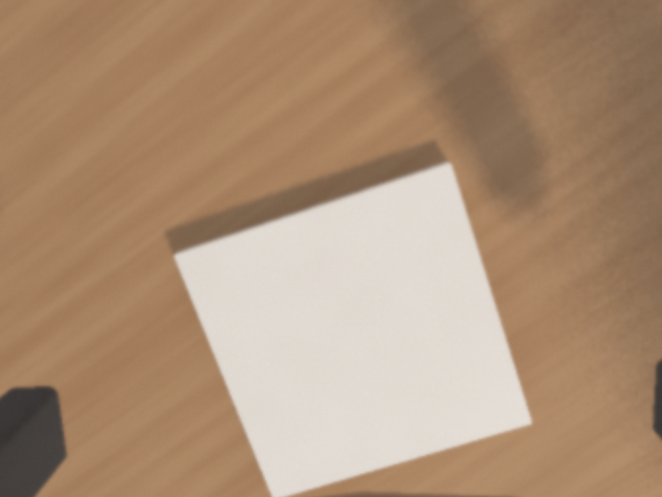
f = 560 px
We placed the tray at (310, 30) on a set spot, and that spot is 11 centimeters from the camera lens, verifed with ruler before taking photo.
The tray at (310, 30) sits 11 centimeters from the camera.
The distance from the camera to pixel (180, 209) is 12 centimeters.
